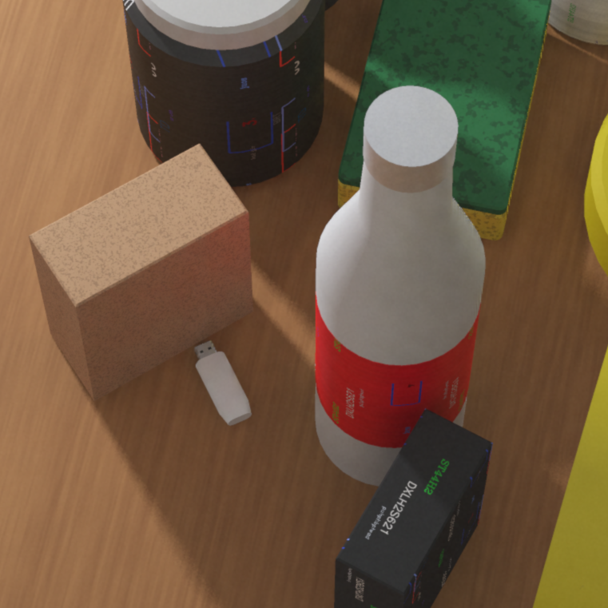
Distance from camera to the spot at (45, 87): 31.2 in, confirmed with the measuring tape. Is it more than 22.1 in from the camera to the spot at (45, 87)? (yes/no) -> Yes.
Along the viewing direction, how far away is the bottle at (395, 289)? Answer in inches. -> Approx. 24.4 in.
